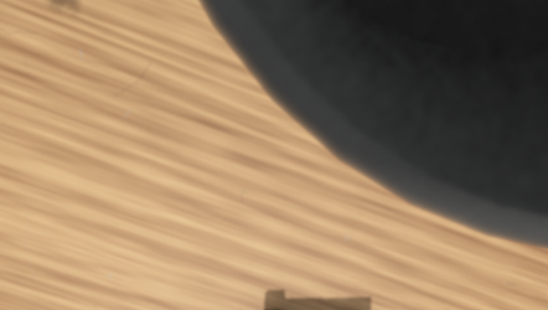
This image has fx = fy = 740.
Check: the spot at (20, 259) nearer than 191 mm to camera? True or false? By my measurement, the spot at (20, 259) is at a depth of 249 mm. false
